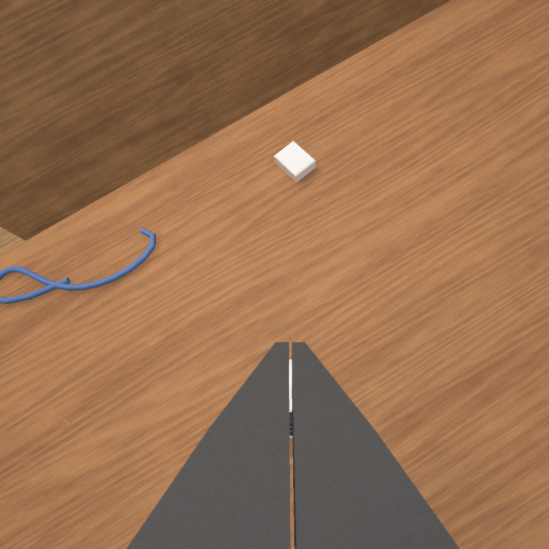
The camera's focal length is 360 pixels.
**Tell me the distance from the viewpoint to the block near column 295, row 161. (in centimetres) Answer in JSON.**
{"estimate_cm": 31.9}

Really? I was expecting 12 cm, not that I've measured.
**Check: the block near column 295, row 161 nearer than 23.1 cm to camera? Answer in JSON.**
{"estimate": false}

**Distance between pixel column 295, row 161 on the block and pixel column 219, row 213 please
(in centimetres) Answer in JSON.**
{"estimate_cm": 8.2}

